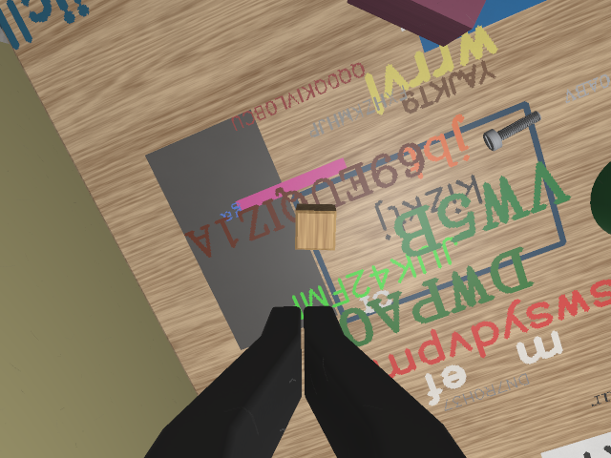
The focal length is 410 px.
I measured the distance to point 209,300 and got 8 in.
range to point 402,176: 7.3 in
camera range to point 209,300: 8 in
